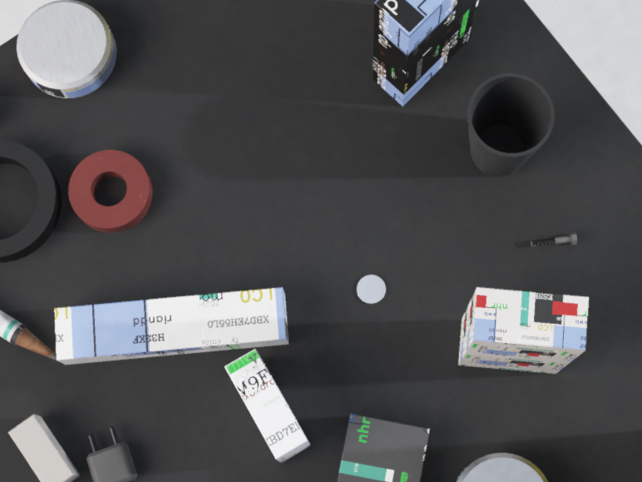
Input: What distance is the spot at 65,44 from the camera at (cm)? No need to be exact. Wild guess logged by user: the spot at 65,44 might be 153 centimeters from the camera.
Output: 122
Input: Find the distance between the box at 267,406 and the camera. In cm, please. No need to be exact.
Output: 111
